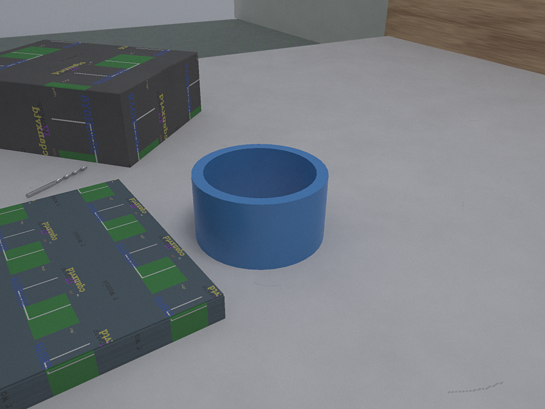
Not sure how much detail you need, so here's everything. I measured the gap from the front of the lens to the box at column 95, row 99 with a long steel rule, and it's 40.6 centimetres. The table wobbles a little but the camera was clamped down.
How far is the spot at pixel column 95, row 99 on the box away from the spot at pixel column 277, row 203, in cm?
approximately 21.5 cm
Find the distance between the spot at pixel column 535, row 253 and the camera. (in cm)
approximately 32.6 cm
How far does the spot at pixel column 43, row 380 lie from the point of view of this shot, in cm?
approximately 21.4 cm
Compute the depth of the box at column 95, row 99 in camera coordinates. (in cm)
40.6 cm
